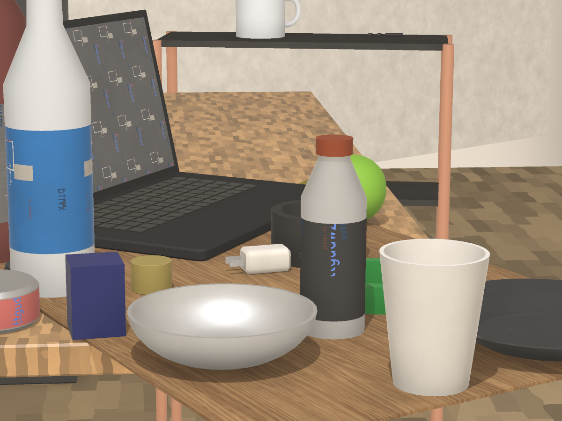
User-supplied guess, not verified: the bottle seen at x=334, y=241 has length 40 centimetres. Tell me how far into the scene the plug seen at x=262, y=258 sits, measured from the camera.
132.7 centimetres or so.
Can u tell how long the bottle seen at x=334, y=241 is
I'd say 16.5 centimetres.
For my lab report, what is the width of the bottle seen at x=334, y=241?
5.2 centimetres wide.
